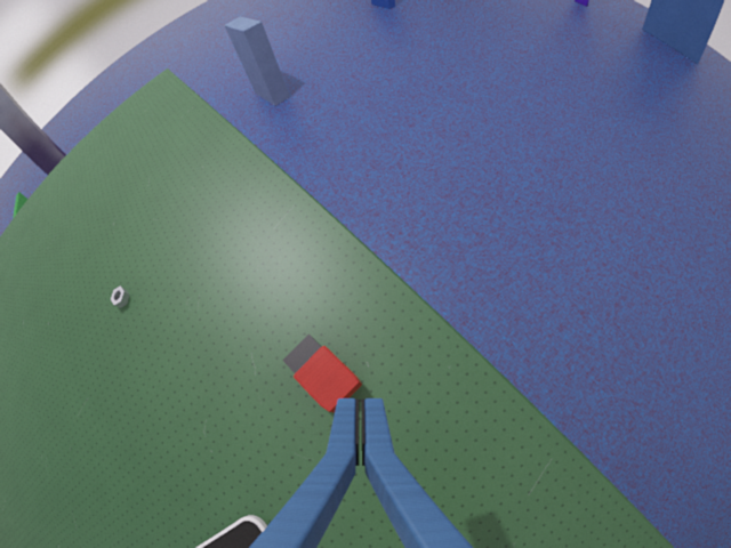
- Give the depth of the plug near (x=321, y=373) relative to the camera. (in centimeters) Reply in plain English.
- Maybe 19.1 cm.
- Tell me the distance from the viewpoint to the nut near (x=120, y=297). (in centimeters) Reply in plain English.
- Close to 24.7 cm.
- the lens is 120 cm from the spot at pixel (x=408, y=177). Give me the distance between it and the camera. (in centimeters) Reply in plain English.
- You said it's 120 cm.
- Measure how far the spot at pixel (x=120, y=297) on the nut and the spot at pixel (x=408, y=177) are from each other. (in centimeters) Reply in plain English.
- I get 108.7 cm.
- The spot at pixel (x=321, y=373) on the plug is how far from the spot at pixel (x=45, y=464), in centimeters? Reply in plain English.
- It comes to 33.2 cm.
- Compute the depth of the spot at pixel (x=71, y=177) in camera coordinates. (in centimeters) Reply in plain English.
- It's 38.2 cm away.
